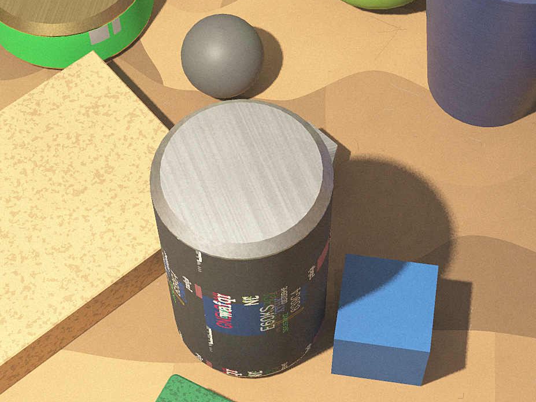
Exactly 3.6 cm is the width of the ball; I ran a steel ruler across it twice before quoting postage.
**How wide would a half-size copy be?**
1.8 cm.

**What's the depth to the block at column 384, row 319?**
Approximately 46.5 cm.

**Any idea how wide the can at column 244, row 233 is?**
Approximately 5.8 cm.

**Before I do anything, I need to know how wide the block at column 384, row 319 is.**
Approximately 3.5 cm.

